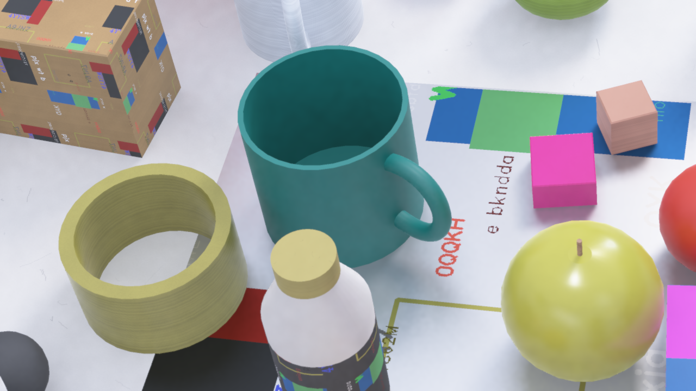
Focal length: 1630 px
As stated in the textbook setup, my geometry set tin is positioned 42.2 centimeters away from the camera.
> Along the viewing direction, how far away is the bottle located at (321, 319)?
73.4 centimeters
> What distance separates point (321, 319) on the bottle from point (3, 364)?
18.3 centimeters
